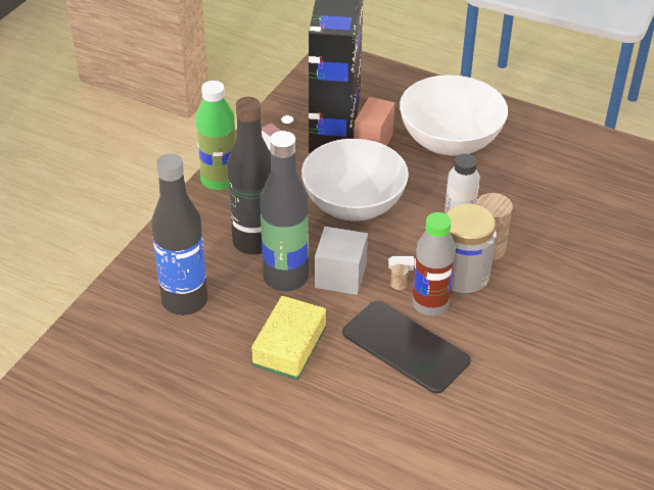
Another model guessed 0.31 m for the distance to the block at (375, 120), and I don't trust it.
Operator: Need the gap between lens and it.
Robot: 1.71 m
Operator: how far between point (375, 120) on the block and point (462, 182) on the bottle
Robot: 0.18 m
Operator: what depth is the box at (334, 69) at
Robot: 1.64 m
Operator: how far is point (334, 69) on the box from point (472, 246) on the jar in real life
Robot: 0.34 m
